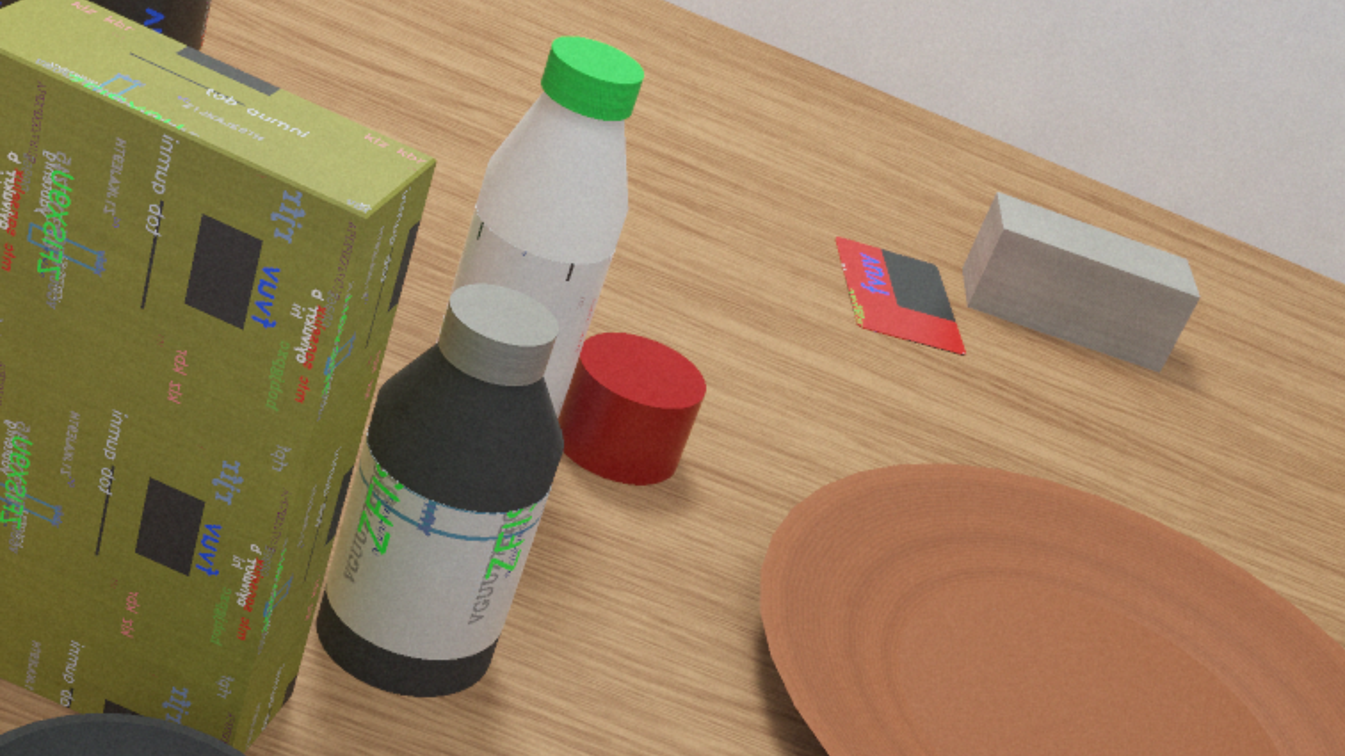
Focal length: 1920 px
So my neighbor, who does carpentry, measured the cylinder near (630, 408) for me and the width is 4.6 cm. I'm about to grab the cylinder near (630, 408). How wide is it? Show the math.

True size ≈ 4.6 cm, as given
There's nothing to calculate: the width is 4.6 cm.
